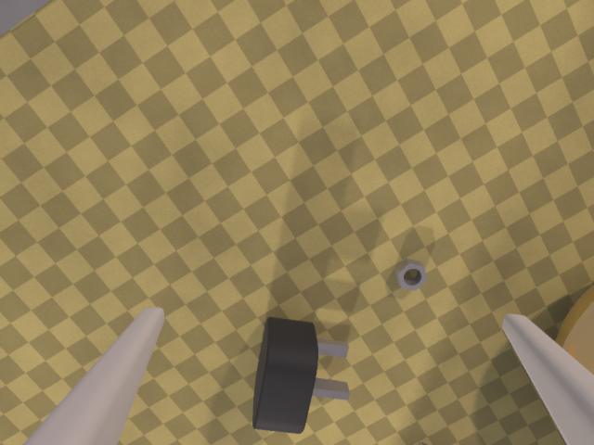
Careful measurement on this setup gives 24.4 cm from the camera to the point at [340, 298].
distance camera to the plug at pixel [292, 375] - 21.1 cm.
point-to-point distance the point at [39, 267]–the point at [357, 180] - 15.2 cm.
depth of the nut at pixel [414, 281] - 24 cm.
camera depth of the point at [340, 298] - 24.4 cm.
